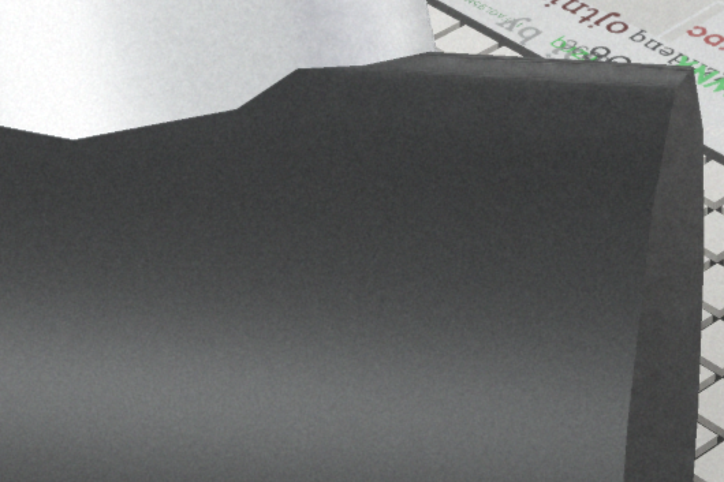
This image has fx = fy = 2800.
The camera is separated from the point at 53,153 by 27.5 centimetres.
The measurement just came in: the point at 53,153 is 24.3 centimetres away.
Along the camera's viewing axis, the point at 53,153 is 24.3 centimetres out.
